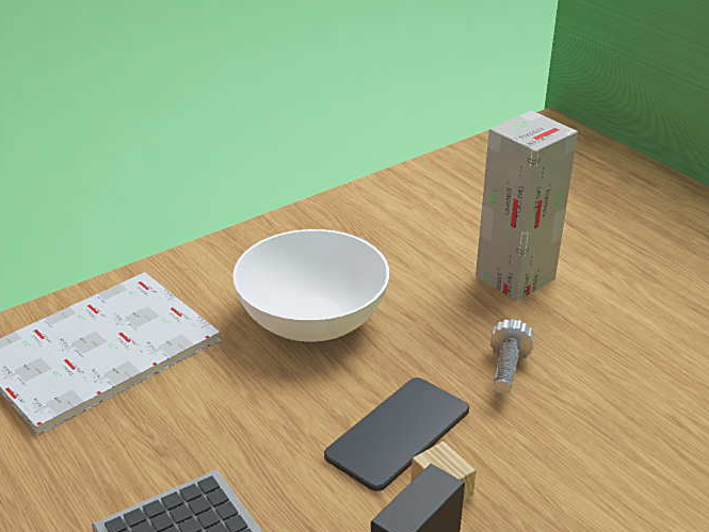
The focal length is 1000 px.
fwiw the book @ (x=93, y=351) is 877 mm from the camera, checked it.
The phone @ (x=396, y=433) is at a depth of 801 mm.
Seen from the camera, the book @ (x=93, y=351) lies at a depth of 877 mm.
